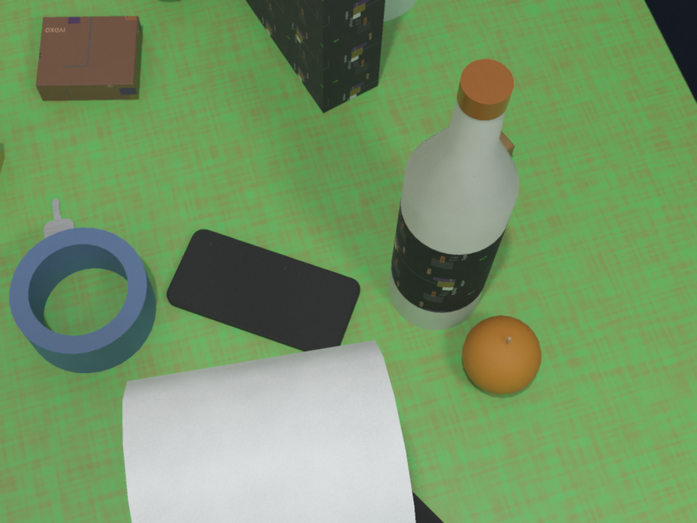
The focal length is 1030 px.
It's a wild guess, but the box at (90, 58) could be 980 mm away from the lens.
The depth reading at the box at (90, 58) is 900 mm.
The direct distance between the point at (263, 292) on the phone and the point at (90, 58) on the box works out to 266 mm.
